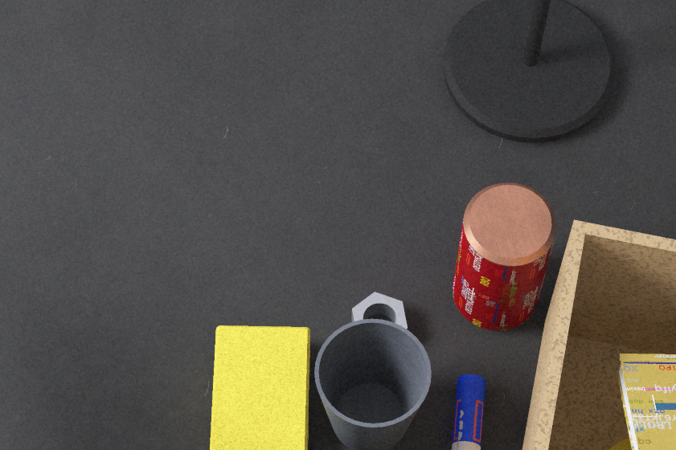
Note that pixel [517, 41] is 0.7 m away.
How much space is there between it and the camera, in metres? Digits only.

0.7

